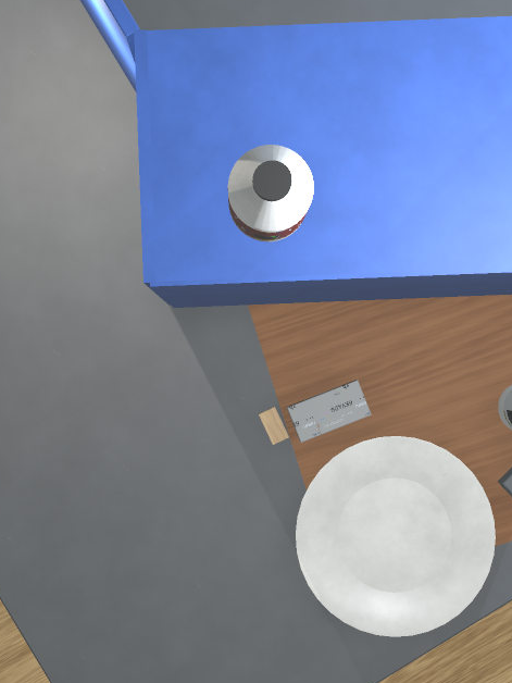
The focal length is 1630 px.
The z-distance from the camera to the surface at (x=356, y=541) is 192 cm.
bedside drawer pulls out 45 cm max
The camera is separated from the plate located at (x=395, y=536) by 192 cm.
